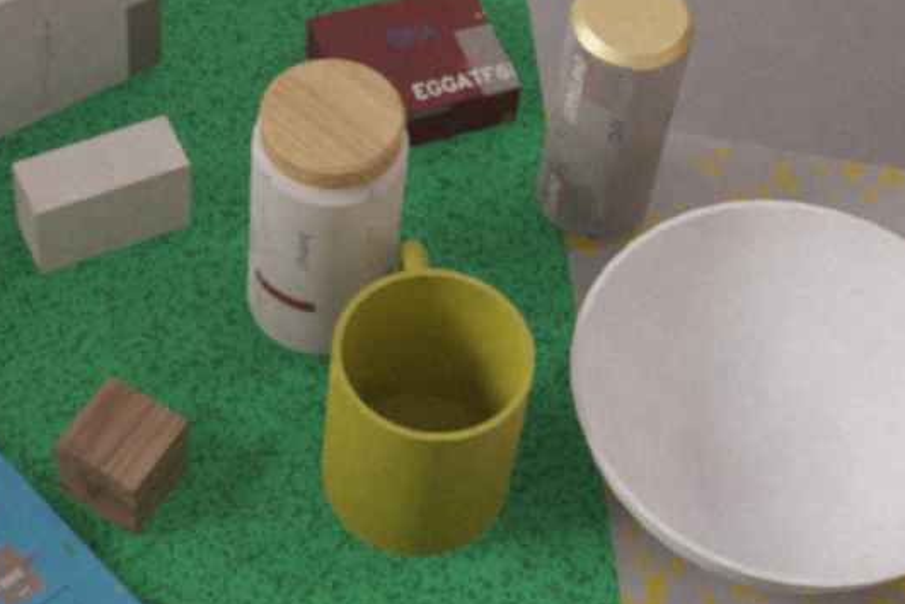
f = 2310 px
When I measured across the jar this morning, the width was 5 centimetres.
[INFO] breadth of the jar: 5 centimetres
